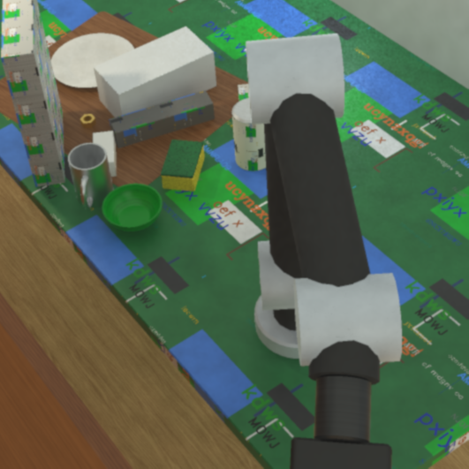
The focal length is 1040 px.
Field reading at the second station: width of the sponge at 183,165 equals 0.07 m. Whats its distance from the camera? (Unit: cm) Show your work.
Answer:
True span ~ 7.0 cm (from the question)
Opposite edges: (165, 160), (200, 170)
Span in the image = sqrt((200 - 165)**2 + (170 - 160)**2) = 36 px
Distance from the camera = focal length * true span / span in the image = 1040 * 7.0 / 36 = 202.2 cm
